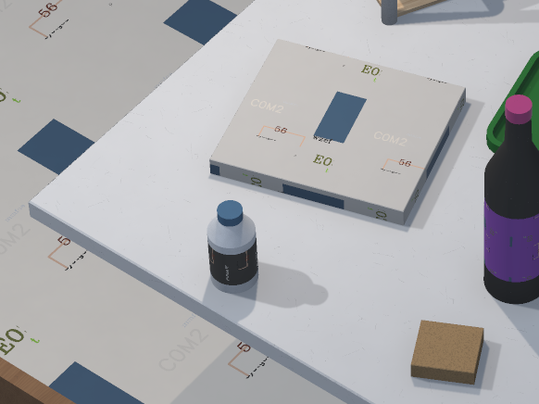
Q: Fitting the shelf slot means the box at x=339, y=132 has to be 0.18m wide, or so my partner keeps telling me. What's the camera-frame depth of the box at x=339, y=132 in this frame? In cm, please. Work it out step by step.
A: Real span ~ 25.7 cm
Edges: (241, 104), (436, 157)
Span in pixels = sqrt((436 - 241)**2 + (157 - 104)**2) = 202 px
Focal length ~ 3350 px
Depth = focal length * real span / span in pixels = 3350 * 25.7 / 202 = 426.2 cm
